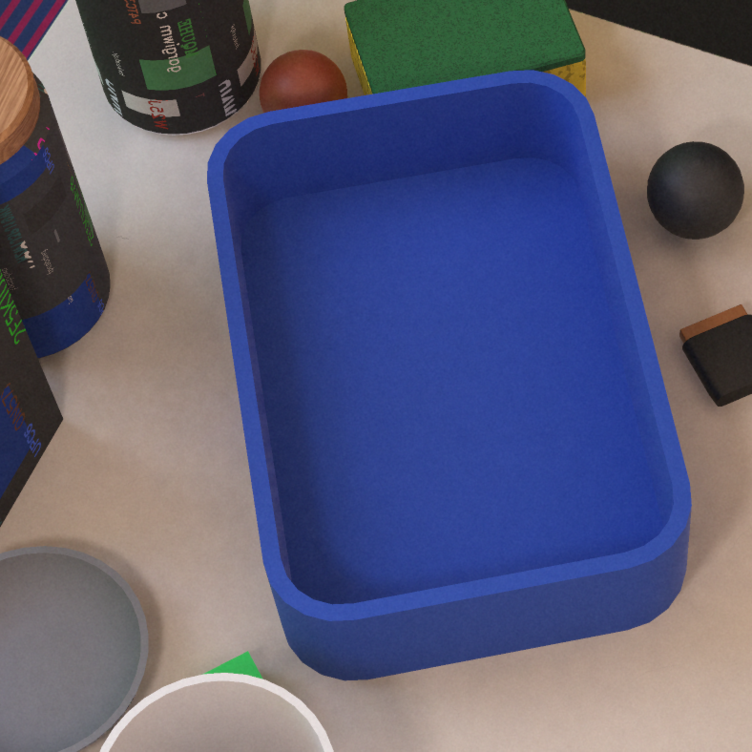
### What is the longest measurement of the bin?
Approximately 25 centimeters.

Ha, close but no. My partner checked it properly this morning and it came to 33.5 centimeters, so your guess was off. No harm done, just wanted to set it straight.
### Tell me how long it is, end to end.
33.5 centimeters end to end.

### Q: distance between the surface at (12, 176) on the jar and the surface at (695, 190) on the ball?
38.4 centimeters

